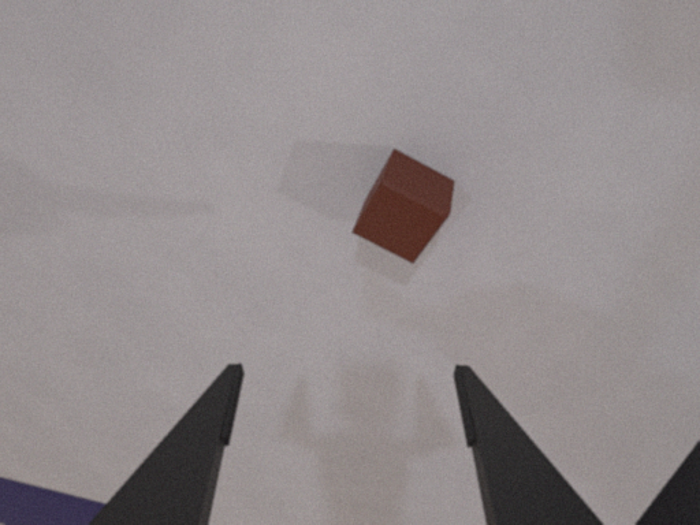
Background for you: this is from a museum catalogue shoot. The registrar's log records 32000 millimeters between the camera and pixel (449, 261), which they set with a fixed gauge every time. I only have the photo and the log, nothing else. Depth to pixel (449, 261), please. Roughly 215 millimeters. The 32000 millimeters figure must have the wrong number or unit.
